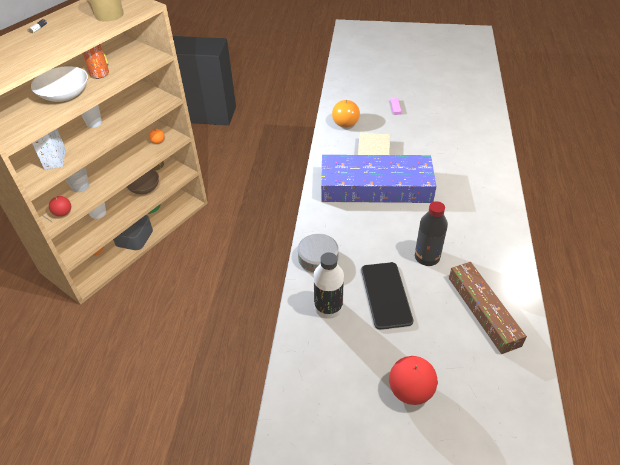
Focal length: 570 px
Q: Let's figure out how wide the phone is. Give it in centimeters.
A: Approximately 7.6 cm.
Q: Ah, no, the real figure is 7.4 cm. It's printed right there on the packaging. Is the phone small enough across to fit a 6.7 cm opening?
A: No.
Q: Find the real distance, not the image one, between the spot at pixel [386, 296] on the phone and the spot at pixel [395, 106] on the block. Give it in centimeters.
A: Approximately 62.5 cm.
